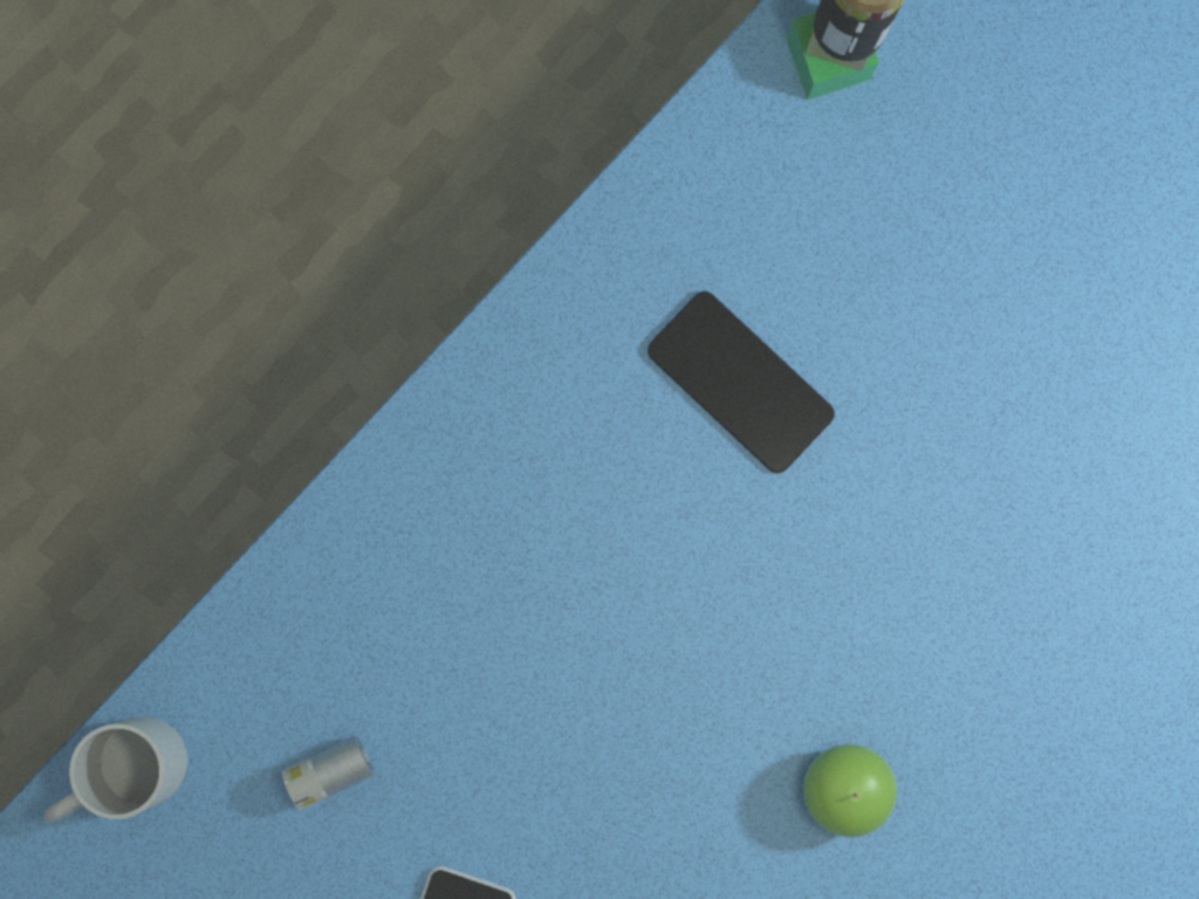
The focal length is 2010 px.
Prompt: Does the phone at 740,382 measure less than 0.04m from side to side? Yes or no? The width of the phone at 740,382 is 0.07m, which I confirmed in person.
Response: No

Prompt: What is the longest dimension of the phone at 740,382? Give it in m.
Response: Around 0.14m

